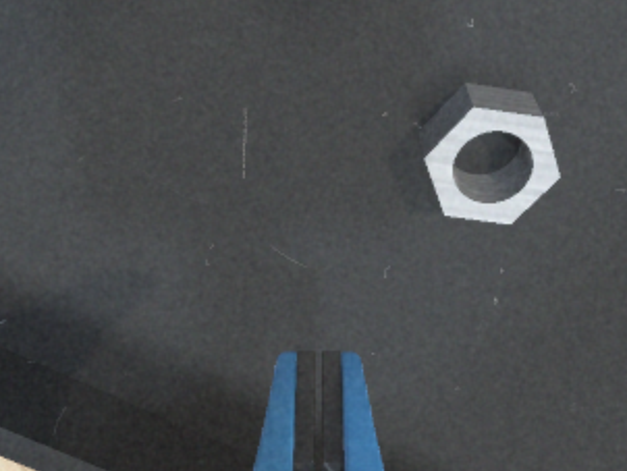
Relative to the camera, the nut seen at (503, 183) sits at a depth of 16.8 cm.
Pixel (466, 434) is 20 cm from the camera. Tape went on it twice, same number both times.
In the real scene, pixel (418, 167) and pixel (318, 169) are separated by 1.7 cm, point to point.
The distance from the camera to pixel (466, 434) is 20 cm.
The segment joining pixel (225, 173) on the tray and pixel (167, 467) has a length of 5.8 cm.
